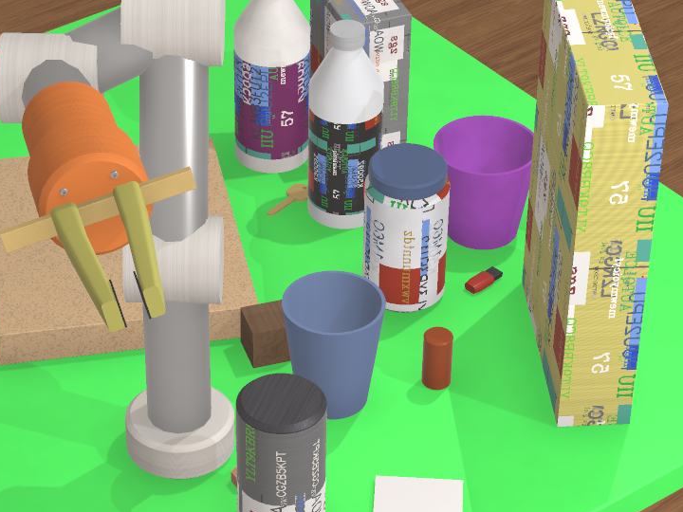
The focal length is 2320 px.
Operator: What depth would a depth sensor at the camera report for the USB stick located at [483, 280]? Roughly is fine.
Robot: 2 m
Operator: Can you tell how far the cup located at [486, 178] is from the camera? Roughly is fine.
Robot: 2 m
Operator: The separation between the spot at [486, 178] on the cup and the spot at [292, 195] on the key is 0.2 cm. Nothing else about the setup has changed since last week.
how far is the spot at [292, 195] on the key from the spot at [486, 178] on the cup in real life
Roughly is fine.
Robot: I think there's been a mix-up: it looks like 0.2 m, not 0.2 cm.
